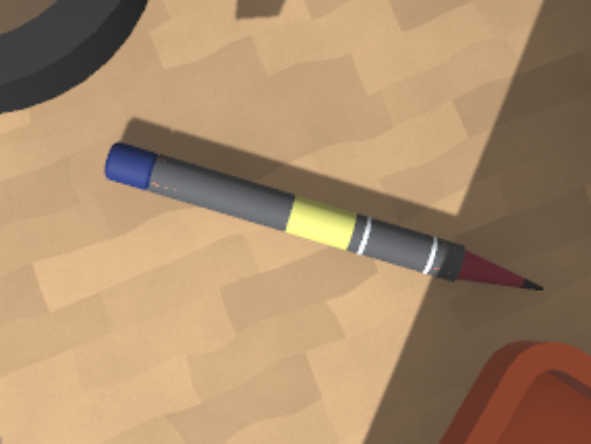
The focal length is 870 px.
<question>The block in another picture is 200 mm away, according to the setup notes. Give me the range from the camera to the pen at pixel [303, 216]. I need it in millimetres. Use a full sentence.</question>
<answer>Relative to the camera, the pen at pixel [303, 216] sits at a depth of 227 mm.</answer>
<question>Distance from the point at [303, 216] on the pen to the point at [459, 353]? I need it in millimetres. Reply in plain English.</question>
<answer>Straight-line distance, the point at [303, 216] on the pen to the point at [459, 353]: 57 mm.</answer>
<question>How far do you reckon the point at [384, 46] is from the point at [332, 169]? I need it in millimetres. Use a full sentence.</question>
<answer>The vector from the point at [384, 46] to the point at [332, 169] has a length of 38 mm.</answer>
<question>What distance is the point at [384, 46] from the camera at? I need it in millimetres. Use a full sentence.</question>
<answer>The camera is separated from the point at [384, 46] by 245 mm.</answer>
